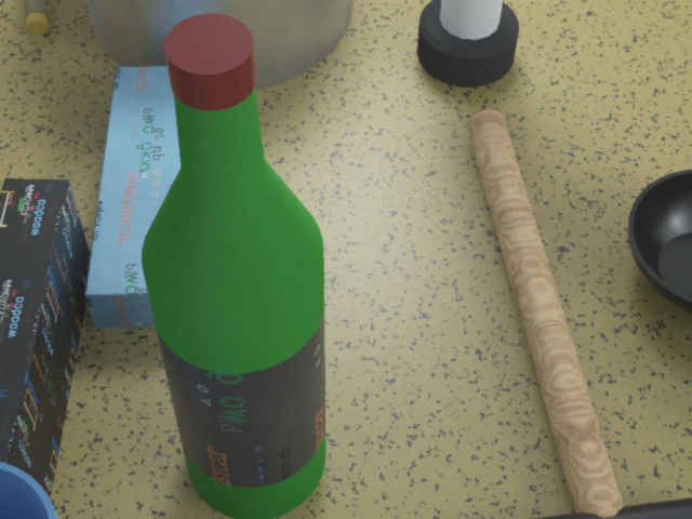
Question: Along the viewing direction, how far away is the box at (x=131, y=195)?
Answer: Approximately 688 mm.

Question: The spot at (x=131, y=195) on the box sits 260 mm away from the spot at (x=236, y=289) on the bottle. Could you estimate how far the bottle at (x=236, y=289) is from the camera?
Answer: Approximately 434 mm.

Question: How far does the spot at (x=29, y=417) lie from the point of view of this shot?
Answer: Approximately 552 mm.

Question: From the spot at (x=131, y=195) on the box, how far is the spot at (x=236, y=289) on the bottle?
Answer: 260 mm.

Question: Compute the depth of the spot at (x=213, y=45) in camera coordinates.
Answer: Approximately 374 mm.

